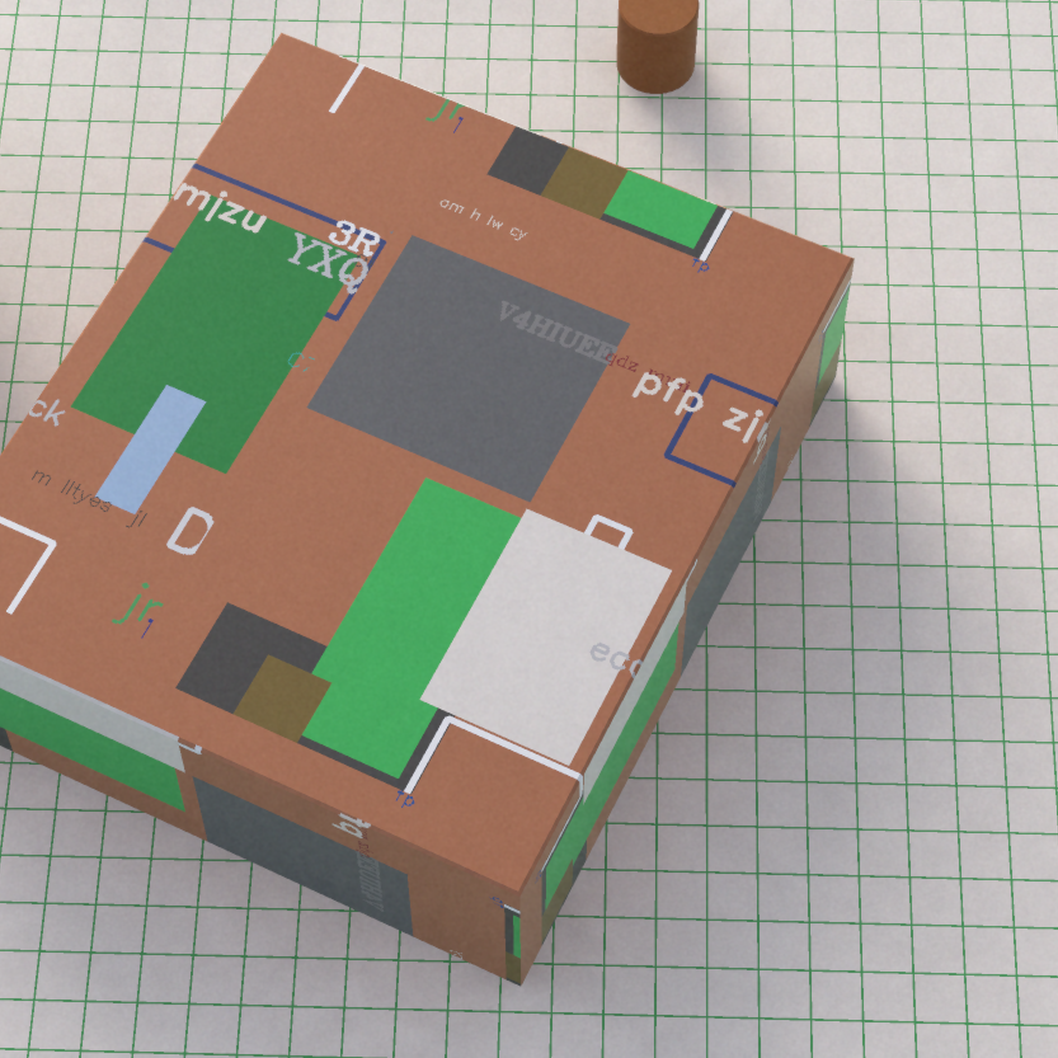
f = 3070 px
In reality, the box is 0.177m wide.
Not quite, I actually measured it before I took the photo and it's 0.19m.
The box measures 0.19m across.
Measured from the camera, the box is 0.82m away.
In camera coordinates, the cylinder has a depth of 0.941m.
